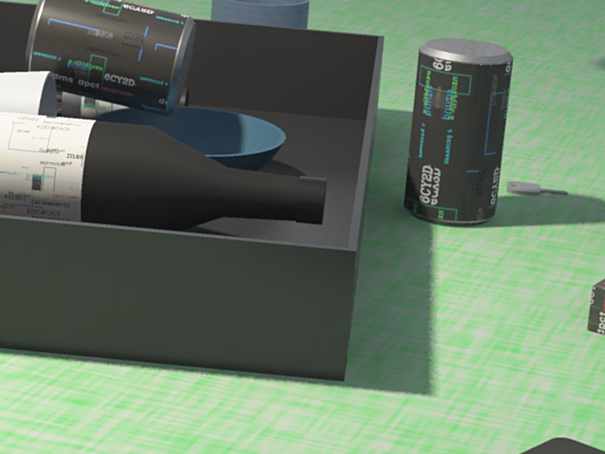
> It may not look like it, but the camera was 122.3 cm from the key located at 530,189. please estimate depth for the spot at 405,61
The range from the camera to the spot at 405,61 is 158.1 cm.
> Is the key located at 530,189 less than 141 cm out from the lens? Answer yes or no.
yes
